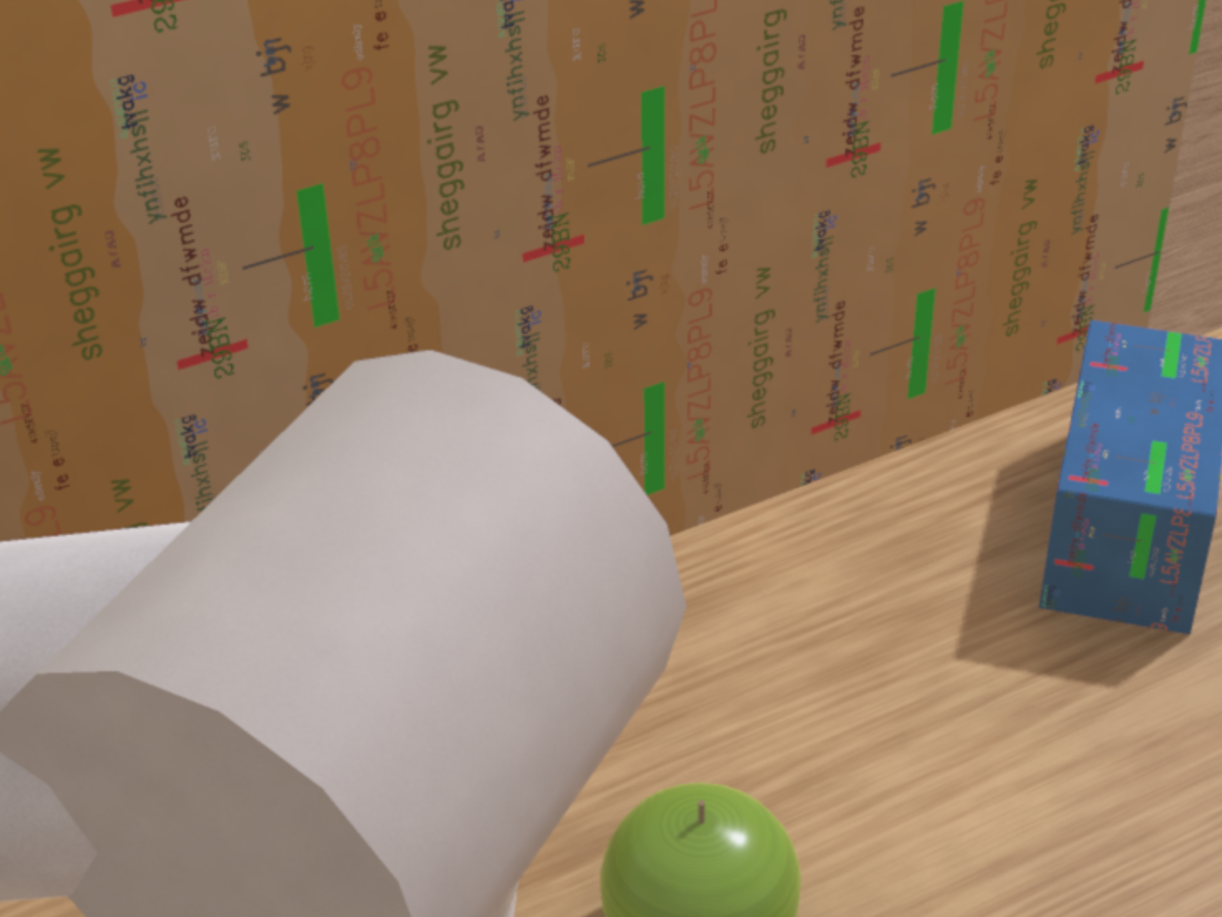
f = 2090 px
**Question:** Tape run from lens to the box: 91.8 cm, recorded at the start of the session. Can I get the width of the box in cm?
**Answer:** 6.7 cm

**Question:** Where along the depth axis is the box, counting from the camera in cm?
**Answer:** 91.8 cm

